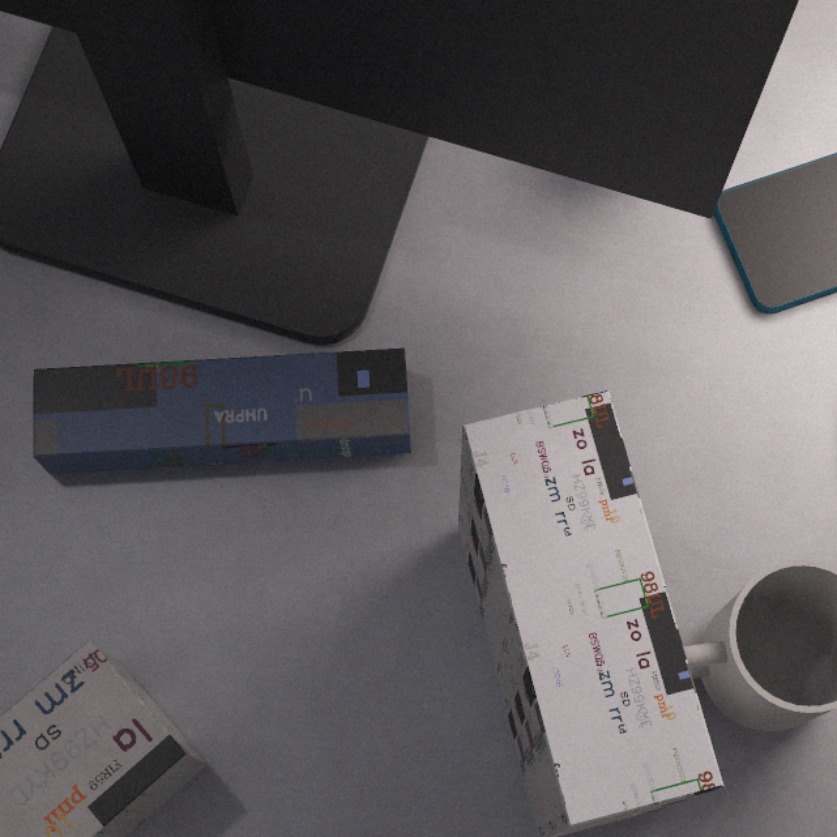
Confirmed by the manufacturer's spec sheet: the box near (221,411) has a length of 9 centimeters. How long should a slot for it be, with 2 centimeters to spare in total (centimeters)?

11 centimeters

